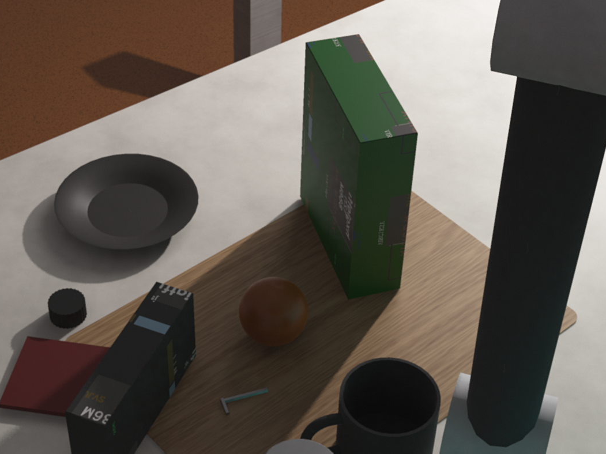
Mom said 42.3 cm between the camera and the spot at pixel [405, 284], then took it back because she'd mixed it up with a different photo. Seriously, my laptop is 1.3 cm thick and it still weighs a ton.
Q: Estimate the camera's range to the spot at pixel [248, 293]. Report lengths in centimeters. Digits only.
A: 121.7
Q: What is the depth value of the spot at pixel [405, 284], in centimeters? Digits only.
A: 131.1
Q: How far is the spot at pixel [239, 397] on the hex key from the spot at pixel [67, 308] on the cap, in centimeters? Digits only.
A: 19.6
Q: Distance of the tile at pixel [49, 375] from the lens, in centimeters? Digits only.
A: 120.4
